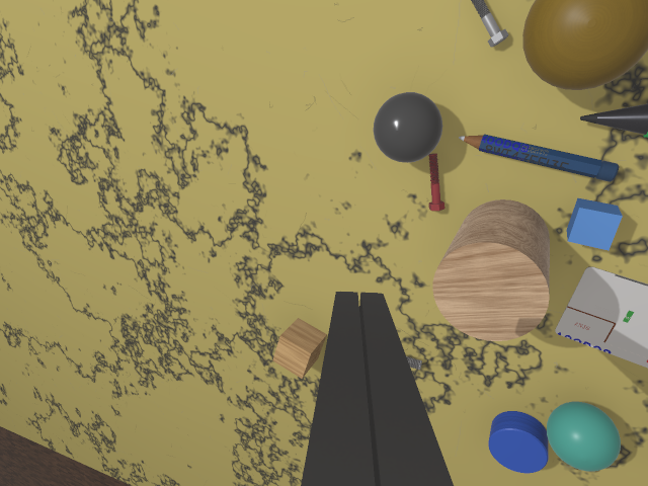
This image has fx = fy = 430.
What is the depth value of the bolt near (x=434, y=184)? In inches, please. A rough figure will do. 11 in
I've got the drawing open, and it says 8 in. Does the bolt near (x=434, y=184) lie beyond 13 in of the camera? no
